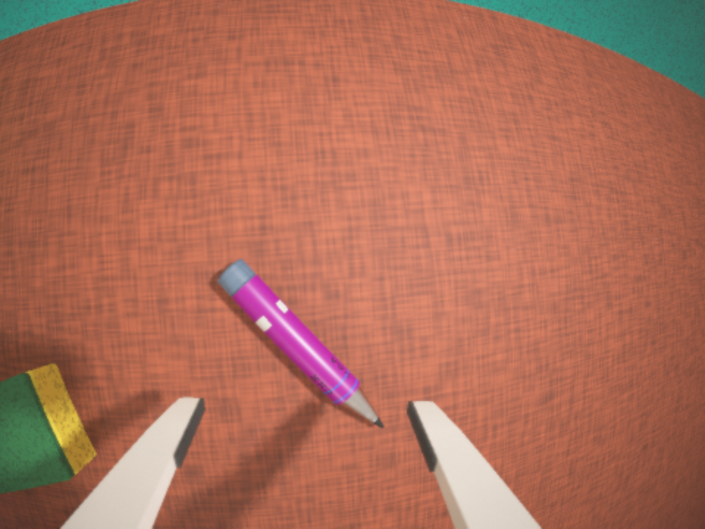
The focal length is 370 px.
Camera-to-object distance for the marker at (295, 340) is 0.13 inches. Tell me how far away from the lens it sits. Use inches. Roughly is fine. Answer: 0.13 inches can't be right. It looks like about 7 inches.
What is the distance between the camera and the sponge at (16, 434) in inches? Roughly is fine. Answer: It's roughly 4 inches from the lens.
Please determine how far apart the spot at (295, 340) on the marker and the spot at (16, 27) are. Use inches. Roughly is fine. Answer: That's roughly 60 inches.
